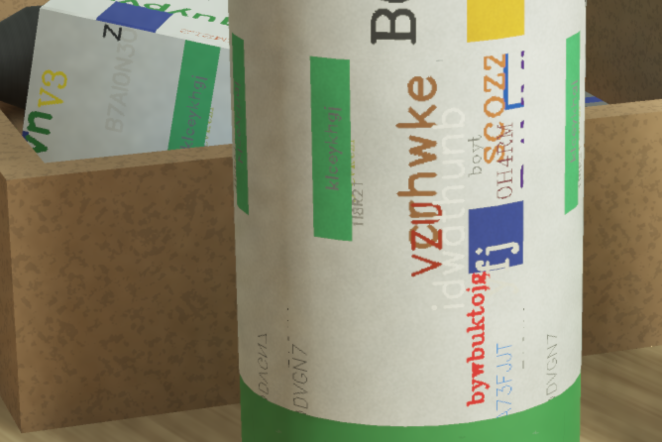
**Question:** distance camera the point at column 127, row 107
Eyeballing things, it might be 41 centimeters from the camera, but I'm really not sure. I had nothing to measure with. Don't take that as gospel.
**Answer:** 81.3 centimeters

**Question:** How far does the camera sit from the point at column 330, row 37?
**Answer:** 55.2 centimeters

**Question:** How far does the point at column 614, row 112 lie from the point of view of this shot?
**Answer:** 71.9 centimeters

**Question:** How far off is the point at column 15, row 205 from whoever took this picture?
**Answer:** 66.3 centimeters

